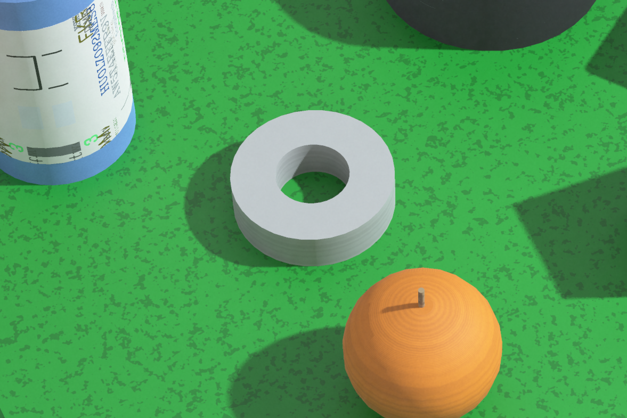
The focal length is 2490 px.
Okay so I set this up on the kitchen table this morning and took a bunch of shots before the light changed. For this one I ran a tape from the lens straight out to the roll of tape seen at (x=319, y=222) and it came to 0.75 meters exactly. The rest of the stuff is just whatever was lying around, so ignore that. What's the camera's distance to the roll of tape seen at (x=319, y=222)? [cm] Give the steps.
Distance = 75.0 cm (given)
There's nothing to calculate: the depth is 75.0 cm.
